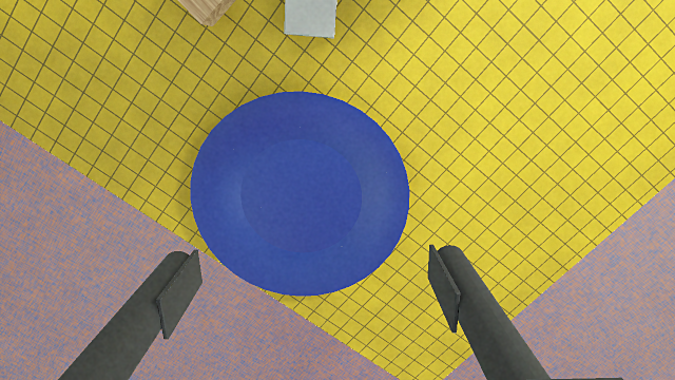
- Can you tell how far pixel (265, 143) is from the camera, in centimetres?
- Roughly 36.1 cm from the viewpoint.
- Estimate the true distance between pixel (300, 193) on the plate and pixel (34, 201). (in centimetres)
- They're about 105.6 cm apart.
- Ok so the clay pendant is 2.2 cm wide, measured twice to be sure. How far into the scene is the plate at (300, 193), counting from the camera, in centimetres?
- Close to 38.1 cm.
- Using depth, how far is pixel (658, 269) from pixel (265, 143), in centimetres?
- That's roughly 132.1 cm.
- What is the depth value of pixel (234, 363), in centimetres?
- Roughly 126.1 cm from the viewpoint.
